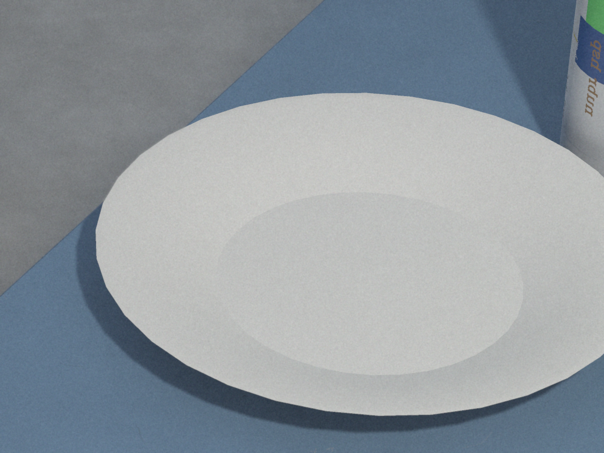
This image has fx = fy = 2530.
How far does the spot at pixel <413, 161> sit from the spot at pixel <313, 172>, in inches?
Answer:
1.3 inches
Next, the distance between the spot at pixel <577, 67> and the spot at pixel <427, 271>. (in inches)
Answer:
3.4 inches
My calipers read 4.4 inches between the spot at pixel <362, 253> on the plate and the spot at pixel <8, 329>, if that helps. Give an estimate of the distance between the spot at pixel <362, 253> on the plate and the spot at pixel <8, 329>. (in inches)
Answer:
4.4 inches
